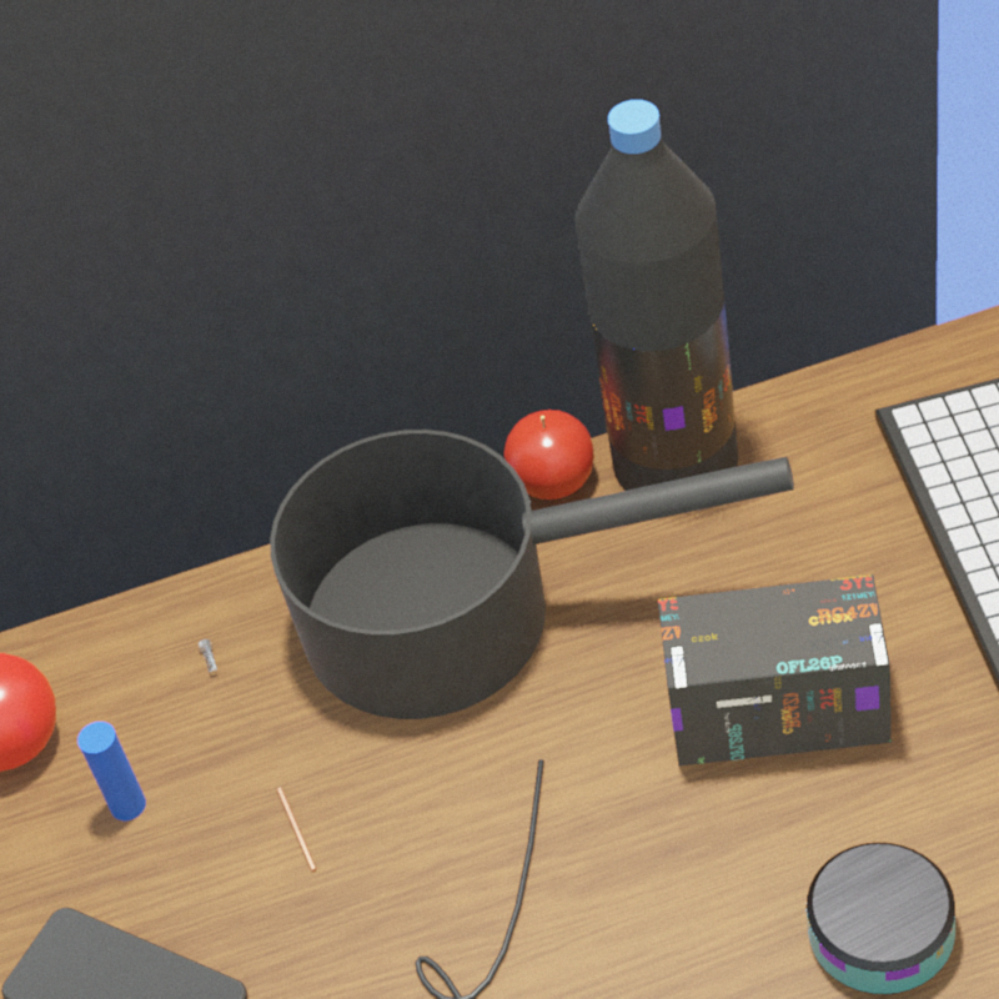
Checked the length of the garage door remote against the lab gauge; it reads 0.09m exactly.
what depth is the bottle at Roughly 1.45m.
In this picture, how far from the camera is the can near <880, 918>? It's 1.33m away.
